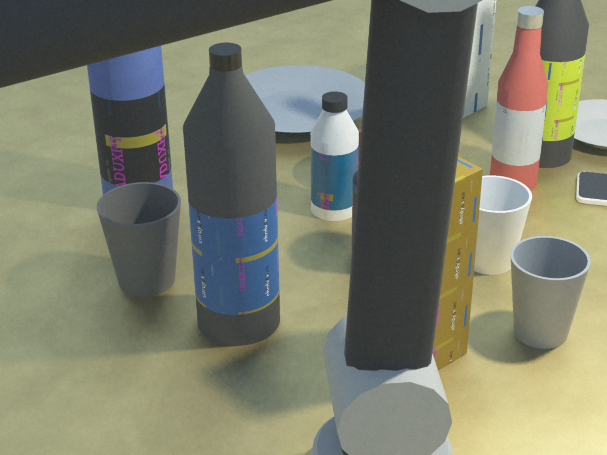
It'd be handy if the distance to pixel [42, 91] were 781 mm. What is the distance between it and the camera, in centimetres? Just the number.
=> 167.7
